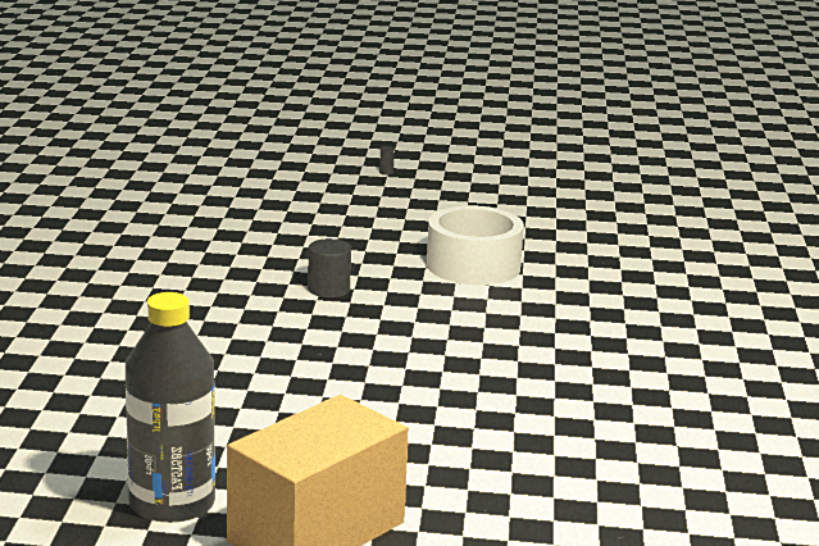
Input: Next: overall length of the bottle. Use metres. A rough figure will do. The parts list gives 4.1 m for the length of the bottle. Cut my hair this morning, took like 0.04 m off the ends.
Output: That 4.1 m doesn't fit this picture. I'd estimate 0.17 m.
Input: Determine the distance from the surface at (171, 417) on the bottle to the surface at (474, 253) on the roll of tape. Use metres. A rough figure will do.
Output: About 0.52 m apart.
